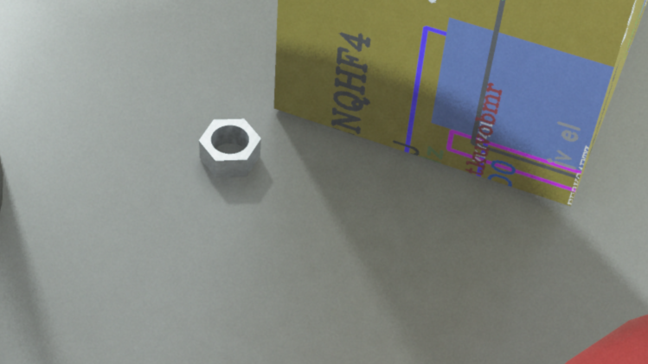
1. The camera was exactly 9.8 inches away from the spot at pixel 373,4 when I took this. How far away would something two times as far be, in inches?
19.6 inches
